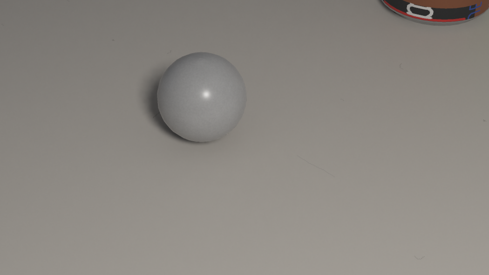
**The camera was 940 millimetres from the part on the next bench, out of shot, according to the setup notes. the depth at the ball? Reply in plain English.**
In camera coordinates, the ball has a depth of 389 millimetres.

